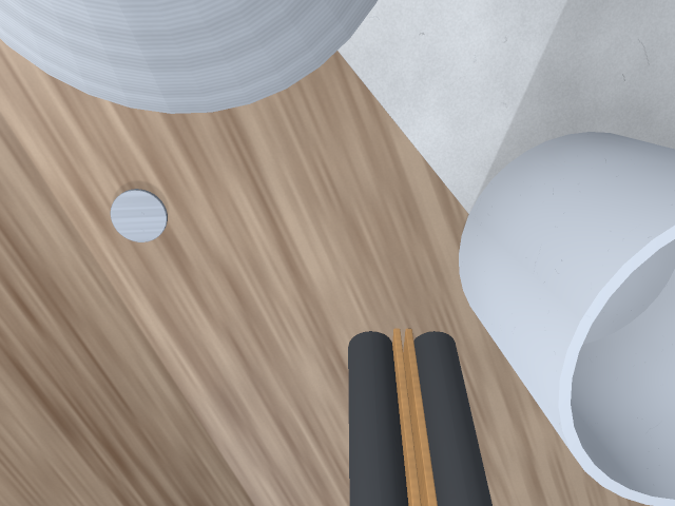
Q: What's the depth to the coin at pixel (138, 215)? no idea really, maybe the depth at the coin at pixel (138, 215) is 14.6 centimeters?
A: 18.4 centimeters.
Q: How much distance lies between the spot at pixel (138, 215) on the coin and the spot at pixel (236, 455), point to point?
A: Estimated: 11.4 centimeters.
